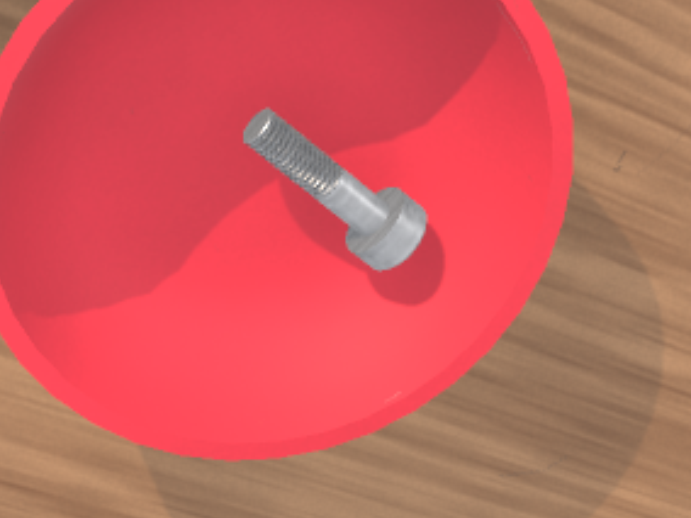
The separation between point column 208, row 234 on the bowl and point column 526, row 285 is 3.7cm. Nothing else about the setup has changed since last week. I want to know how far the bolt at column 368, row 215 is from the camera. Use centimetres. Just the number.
15.1
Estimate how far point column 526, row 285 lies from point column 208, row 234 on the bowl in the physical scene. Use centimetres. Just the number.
3.7
